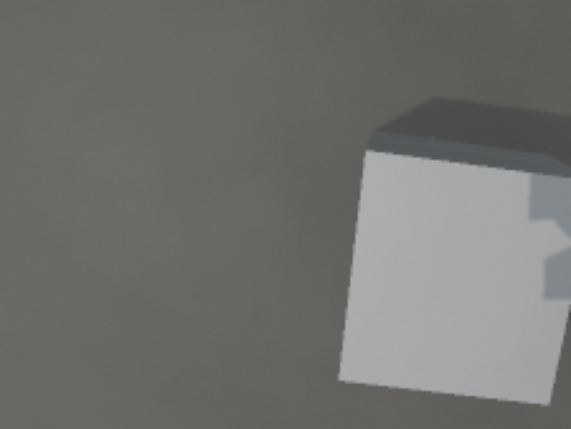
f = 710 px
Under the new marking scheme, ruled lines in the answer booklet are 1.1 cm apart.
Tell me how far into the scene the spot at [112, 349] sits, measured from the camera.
I'd say 23.4 cm.
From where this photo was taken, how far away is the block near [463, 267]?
I'd estimate 16 cm.
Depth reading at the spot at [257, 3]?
Close to 20.7 cm.
